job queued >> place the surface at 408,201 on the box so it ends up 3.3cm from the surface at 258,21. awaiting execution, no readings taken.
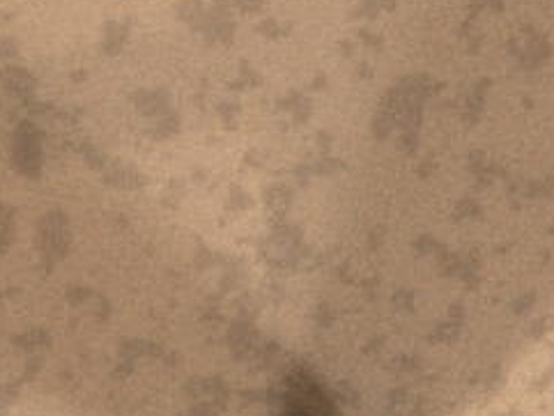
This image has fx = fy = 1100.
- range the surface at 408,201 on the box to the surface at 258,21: 2.8cm.
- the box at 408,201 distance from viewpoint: 12.1cm.
